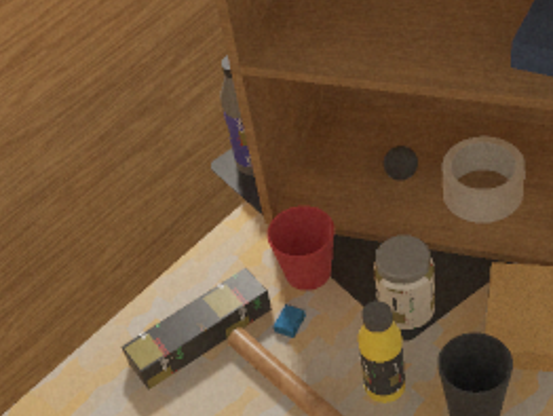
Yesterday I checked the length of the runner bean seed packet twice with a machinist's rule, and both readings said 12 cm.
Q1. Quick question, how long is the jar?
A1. 10.6 cm

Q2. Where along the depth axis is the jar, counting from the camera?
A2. 114.3 cm

